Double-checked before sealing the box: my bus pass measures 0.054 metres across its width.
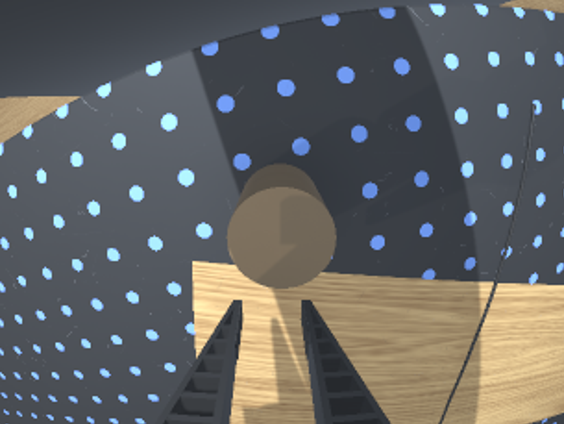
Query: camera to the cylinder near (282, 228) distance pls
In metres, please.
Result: Approx. 0.132 metres
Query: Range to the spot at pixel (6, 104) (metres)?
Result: Approx. 1.004 metres
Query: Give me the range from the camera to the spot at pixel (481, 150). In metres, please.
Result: Approx. 0.182 metres
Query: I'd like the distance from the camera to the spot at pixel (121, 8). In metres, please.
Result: Approx. 0.451 metres
